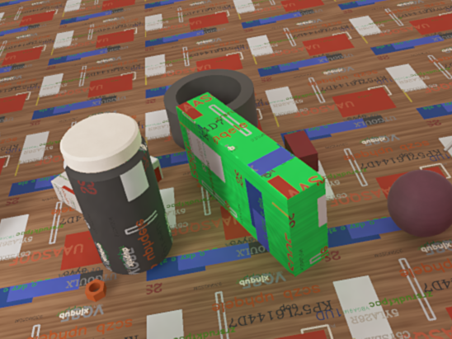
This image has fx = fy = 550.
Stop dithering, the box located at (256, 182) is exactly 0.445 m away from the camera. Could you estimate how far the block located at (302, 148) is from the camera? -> 0.559 m
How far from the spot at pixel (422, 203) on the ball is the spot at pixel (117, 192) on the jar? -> 0.242 m
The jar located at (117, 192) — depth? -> 0.431 m
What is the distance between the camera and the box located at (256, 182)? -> 0.445 m
